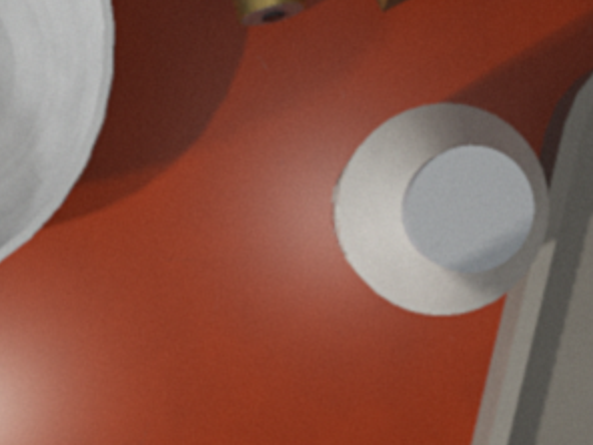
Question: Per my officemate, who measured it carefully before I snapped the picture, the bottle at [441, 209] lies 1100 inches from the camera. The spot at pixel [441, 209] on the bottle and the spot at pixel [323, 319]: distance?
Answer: 5.3 inches

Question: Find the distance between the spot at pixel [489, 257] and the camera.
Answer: 7.5 inches

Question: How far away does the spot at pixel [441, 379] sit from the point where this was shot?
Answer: 12.4 inches

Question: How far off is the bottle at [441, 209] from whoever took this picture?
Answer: It looks closer to 7.5 inches, so I'd double-check that 1100 inches.

